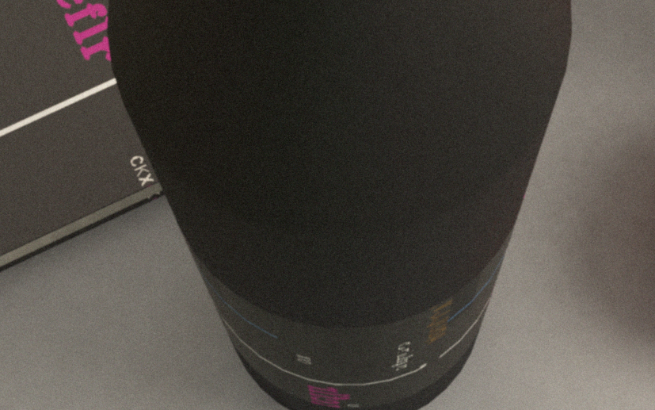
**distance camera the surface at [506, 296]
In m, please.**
0.497 m

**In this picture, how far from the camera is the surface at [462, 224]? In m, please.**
0.28 m

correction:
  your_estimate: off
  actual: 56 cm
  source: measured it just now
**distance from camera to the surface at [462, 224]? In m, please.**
0.56 m

